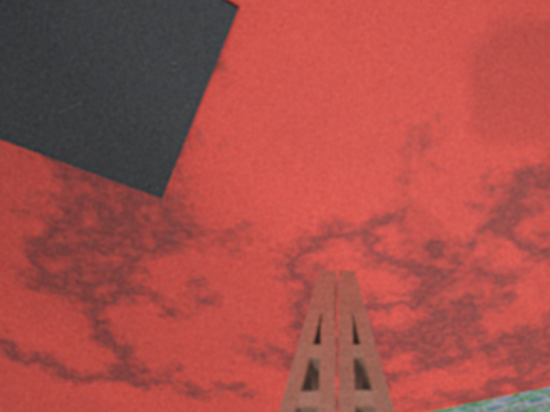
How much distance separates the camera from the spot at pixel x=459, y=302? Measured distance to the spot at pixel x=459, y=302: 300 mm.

300 mm.

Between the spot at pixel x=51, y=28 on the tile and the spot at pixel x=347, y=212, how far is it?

About 151 mm.

